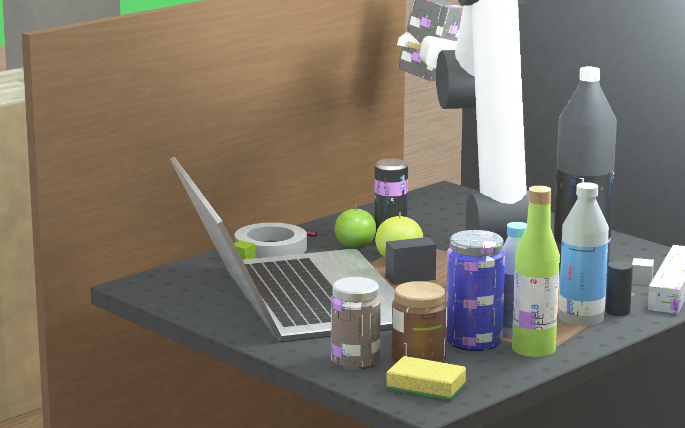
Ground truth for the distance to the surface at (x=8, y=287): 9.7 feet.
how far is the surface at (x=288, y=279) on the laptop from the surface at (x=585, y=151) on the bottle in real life Straight line: 1.2 feet.
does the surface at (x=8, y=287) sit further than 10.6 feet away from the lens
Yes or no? No.
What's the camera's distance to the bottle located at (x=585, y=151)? Depth: 6.8 feet.
